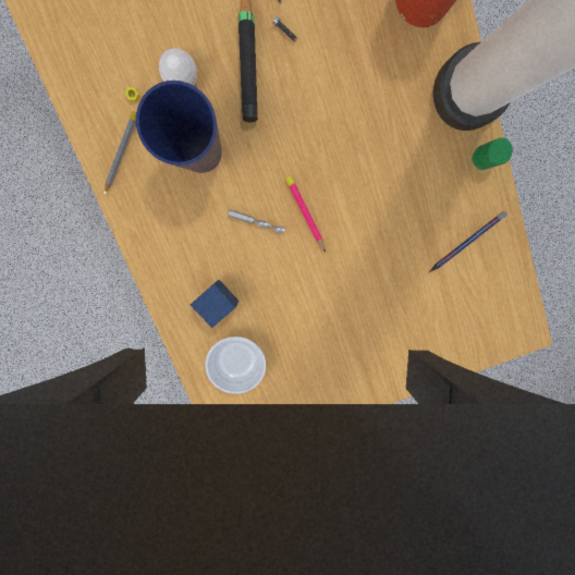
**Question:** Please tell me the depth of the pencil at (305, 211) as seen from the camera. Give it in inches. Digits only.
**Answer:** 15.1

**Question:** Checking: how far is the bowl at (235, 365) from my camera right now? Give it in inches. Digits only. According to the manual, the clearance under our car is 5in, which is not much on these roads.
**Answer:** 16.5

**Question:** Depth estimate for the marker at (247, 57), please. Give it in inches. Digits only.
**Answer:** 13.5

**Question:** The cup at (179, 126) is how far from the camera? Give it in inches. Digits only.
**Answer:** 13.5

